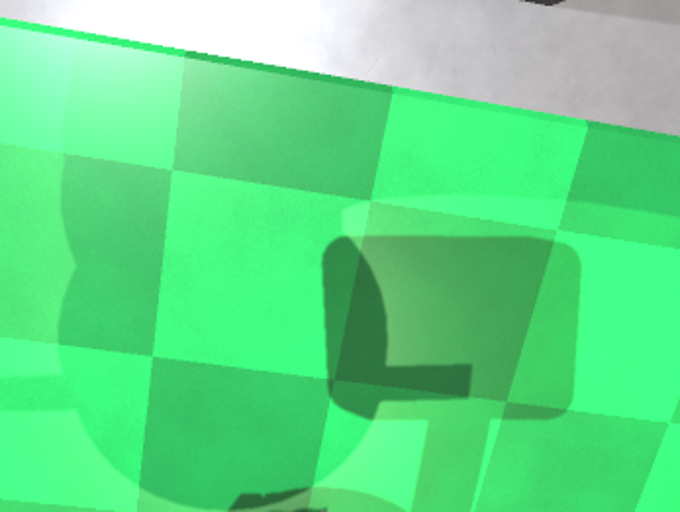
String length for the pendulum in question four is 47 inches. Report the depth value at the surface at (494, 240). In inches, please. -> ~6.3 inches
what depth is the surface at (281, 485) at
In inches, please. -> ~6.7 inches
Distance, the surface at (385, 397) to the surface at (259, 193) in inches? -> ~2.7 inches
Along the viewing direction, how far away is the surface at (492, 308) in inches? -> ~6.5 inches
